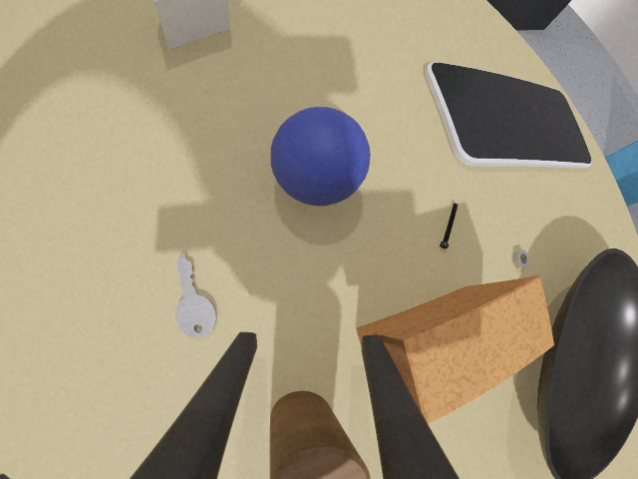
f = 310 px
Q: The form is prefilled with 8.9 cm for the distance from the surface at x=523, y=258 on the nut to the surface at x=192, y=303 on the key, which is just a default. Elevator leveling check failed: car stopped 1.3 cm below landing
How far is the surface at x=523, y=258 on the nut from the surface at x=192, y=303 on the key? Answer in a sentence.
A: Measured point to point, the surface at x=523, y=258 on the nut and the surface at x=192, y=303 on the key are 18.2 cm apart.
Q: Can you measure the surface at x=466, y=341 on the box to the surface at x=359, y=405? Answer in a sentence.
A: Taking depth into account, the surface at x=466, y=341 on the box and the surface at x=359, y=405 are 6.8 cm apart.
